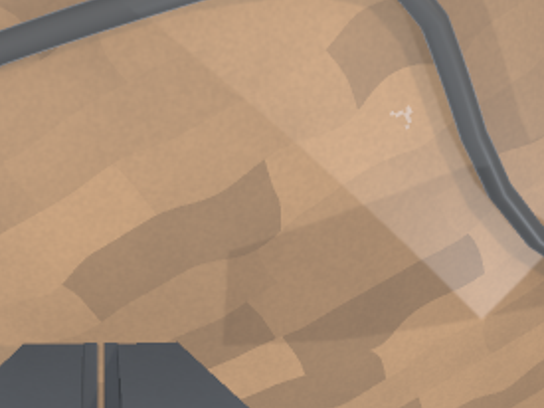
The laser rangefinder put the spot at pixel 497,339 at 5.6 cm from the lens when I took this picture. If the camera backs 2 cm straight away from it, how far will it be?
7.6 cm
